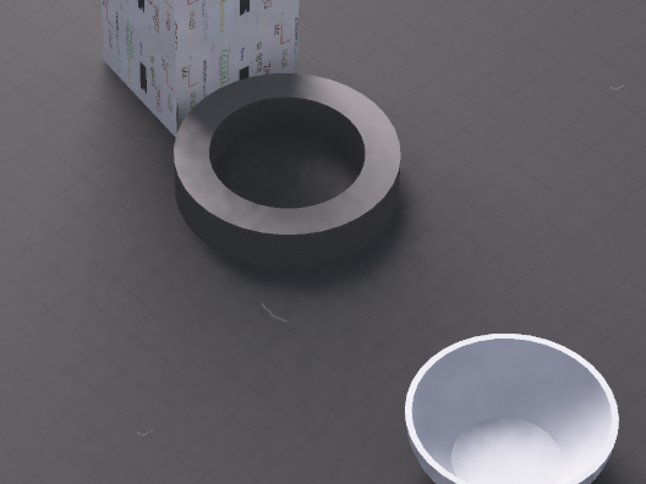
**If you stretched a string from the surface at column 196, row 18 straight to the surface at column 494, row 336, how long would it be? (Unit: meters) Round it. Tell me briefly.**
About 0.2 m apart.

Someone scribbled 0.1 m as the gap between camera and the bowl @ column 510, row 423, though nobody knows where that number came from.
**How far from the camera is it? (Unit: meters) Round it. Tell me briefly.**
Looks like 1.4 m.

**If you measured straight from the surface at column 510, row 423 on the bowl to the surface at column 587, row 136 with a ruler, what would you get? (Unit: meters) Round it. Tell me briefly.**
About 0.2 m.

